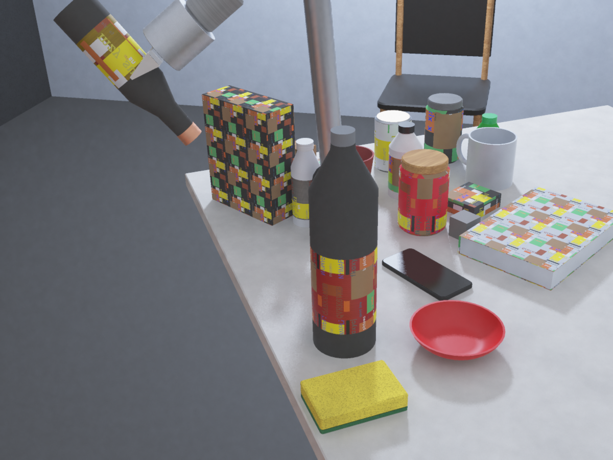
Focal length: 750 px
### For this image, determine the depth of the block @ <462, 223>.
Roughly 1.27 m

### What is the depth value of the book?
Roughly 1.22 m

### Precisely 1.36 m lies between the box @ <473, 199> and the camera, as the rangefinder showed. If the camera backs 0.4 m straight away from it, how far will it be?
1.76 m

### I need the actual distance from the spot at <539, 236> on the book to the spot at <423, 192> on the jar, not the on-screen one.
Roughly 0.2 m

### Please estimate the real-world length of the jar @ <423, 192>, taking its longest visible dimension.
Roughly 0.15 m

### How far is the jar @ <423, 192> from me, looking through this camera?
Roughly 1.26 m

